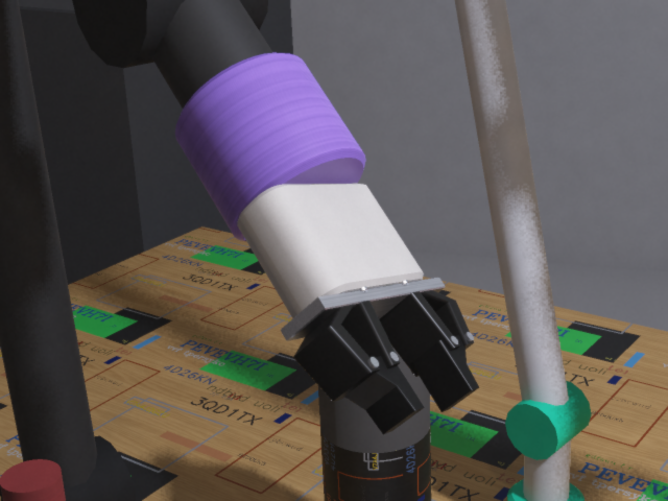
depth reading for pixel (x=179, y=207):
1.92 m
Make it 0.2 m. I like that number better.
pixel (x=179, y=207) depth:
1.92 m
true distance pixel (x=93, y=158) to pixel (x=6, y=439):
0.8 m
